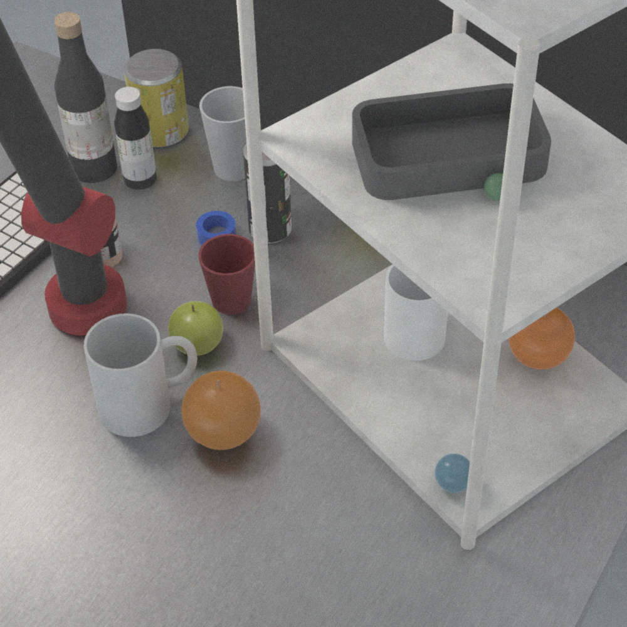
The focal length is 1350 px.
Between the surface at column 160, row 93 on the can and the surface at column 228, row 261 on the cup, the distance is 0.27 m.
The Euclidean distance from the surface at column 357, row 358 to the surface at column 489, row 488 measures 0.22 m.
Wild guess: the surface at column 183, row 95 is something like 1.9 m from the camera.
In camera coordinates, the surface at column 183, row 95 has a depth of 1.75 m.
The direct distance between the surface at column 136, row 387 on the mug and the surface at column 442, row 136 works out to 0.41 m.
